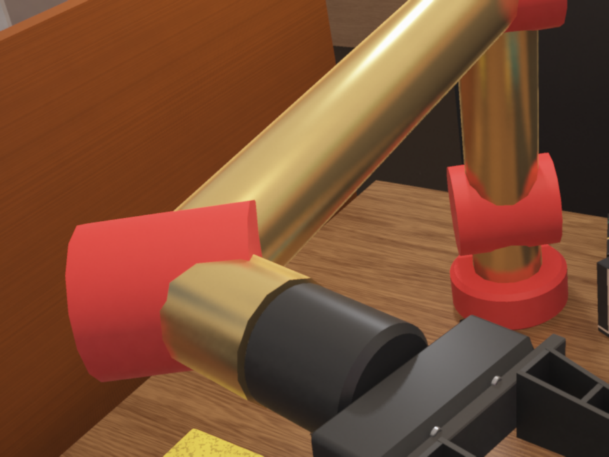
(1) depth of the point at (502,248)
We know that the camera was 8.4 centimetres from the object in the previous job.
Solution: around 74.9 centimetres
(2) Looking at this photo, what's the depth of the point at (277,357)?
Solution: around 35.3 centimetres
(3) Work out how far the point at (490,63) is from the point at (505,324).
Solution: around 22.5 centimetres
